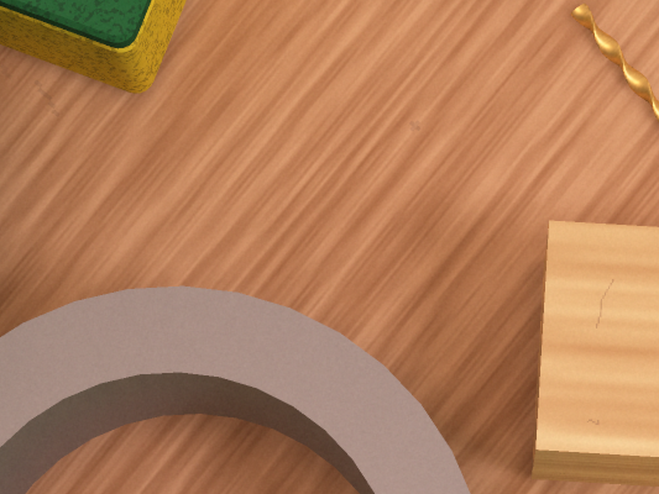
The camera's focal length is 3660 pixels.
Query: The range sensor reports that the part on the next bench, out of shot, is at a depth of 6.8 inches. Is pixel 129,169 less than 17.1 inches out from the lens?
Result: Nope.
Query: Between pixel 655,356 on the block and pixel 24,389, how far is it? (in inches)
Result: 4.2 inches.
